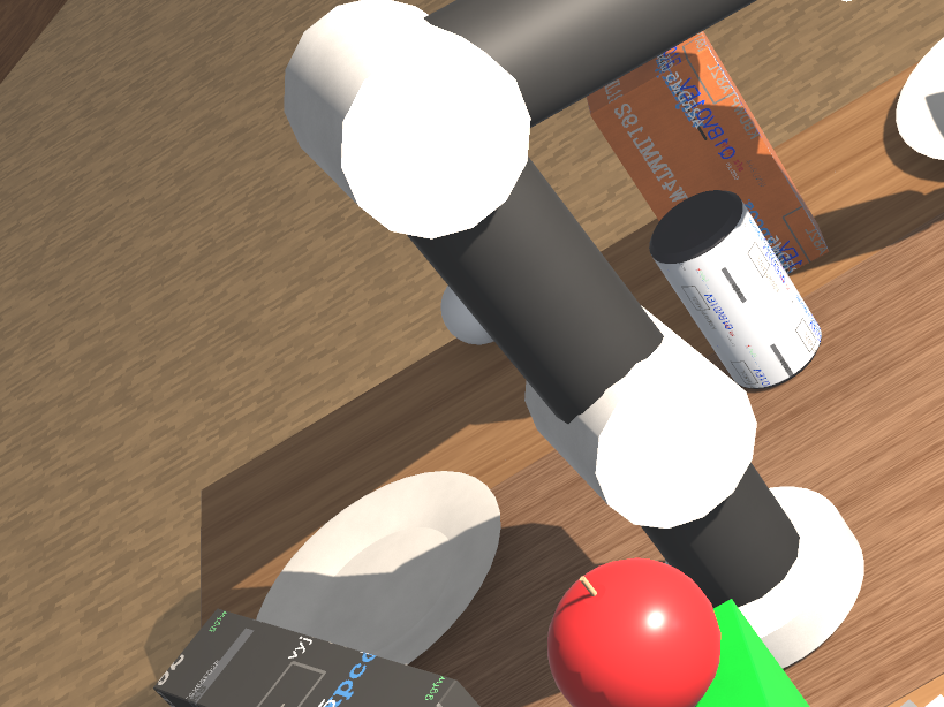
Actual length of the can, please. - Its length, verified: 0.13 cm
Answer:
It looks closer to 0.13m, so I'd double-check that 0.13 cm.
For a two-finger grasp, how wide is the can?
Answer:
I'd say 0.07m.
